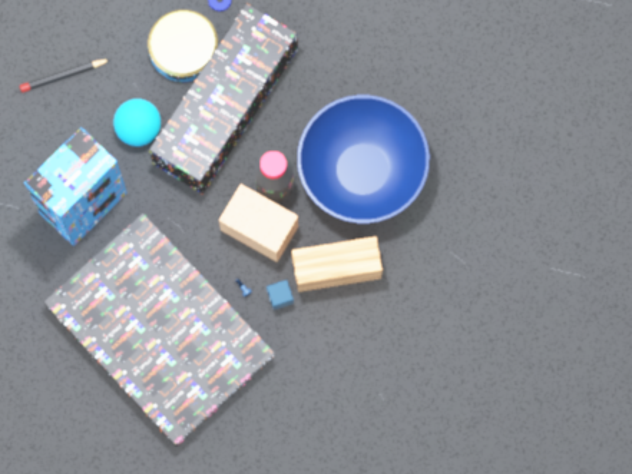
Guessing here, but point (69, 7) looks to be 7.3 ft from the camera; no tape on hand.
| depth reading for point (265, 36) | 9.9 ft. |
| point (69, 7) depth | 10.2 ft. |
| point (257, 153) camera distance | 10 ft. |
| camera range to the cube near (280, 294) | 9.8 ft. |
